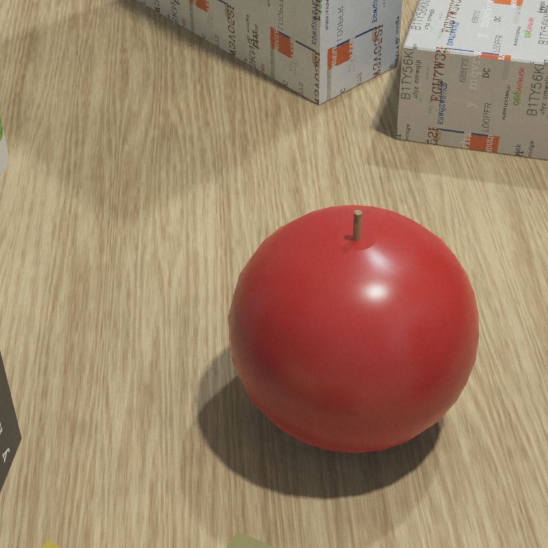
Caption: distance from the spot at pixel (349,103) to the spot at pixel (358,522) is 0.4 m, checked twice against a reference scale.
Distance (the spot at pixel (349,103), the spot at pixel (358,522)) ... 0.4 m
